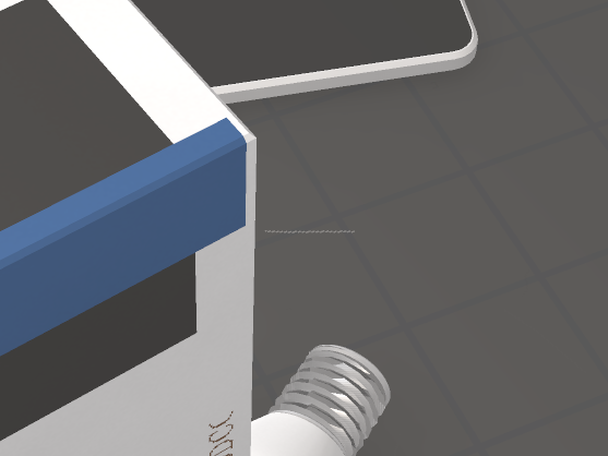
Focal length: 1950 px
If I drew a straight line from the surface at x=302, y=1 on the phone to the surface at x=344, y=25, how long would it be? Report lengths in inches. 0.7
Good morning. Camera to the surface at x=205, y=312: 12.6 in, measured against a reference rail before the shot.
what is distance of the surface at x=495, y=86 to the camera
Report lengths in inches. 26.4
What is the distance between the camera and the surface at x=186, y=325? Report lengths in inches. 12.6
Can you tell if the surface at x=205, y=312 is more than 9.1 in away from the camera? Yes
